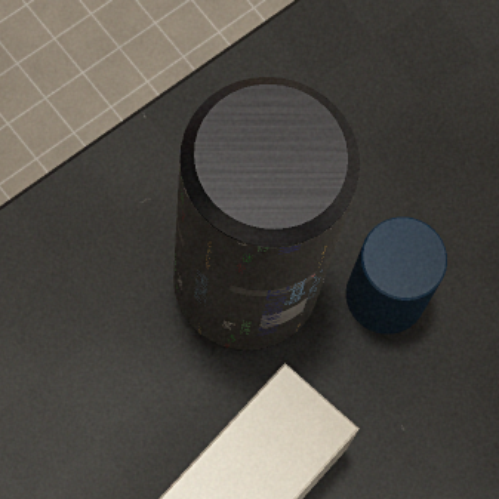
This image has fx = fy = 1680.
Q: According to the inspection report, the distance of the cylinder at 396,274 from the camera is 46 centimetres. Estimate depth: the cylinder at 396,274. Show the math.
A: Distance from the camera = 46.0 cm (your figure)
There's nothing to calculate: the depth is 46.0 cm.
